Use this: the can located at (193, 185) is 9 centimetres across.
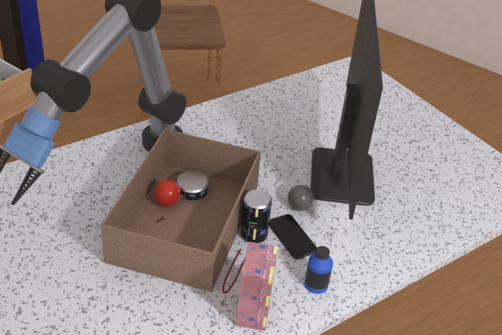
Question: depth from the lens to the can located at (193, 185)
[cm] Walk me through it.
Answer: True size: about 9.0 cm (given)
Edge pixels: (179, 185), (208, 185)
Apparent size = 208 - 179 = 29 px
Focal length: about 690 px
Depth = focal length * true size / apparent size = 690 * 9.0 / 29 = 214.1 cm
